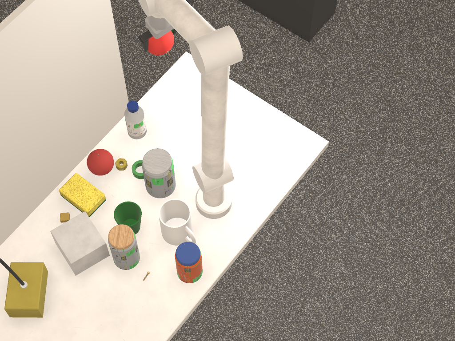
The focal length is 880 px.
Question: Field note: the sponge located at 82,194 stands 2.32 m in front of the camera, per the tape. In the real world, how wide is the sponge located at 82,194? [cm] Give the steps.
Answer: Depth = 232.0 cm (your figure)
Endpoints: (74, 206), (91, 183)
Apparent span = sqrt((91 - 74)**2 + (206 - 183)**2) = 29 px
True span = depth * apparent span / focal length = 232.0 * 29 / 880 = 7.6 cm
